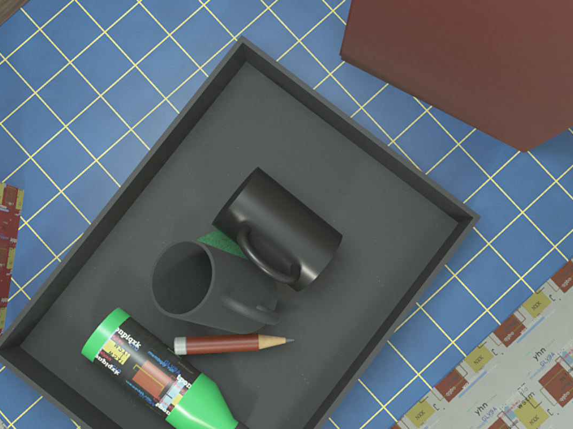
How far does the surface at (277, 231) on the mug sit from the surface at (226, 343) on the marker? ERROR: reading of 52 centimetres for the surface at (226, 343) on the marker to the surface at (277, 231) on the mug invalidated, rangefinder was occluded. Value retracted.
13.6 centimetres
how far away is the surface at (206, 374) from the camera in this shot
87.9 centimetres
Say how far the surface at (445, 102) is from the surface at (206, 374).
38 centimetres
